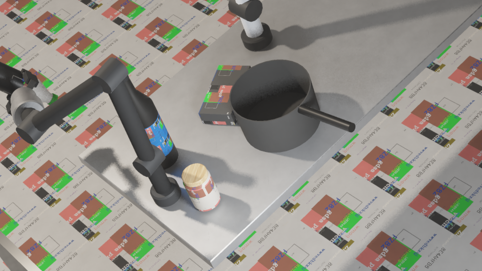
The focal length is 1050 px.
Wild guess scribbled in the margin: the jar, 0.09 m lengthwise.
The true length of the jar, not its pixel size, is 0.12 m.
